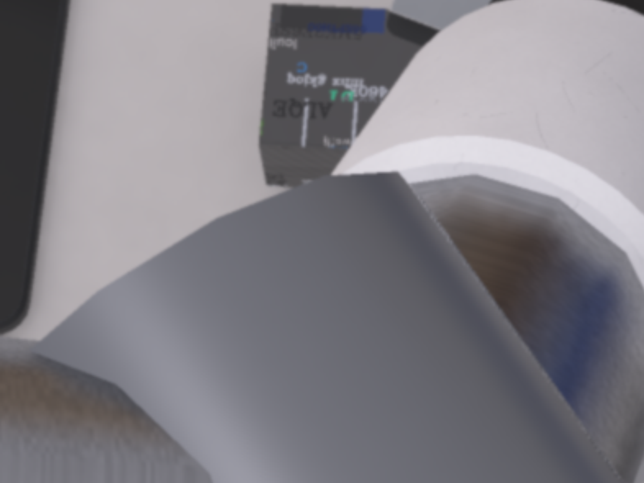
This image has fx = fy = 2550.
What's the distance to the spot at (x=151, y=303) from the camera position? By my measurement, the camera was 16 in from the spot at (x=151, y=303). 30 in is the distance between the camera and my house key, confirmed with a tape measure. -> 16 in.
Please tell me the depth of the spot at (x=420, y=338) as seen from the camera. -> 16 in.
